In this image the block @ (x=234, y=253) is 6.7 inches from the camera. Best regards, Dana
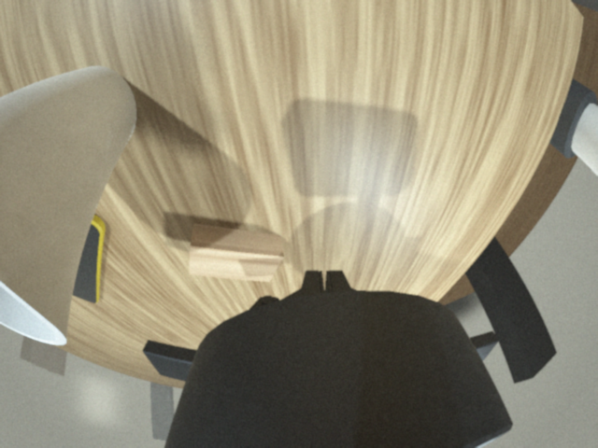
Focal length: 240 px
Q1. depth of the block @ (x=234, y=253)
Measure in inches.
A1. 6.7 inches

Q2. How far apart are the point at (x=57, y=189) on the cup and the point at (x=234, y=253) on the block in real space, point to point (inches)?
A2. 5.3 inches

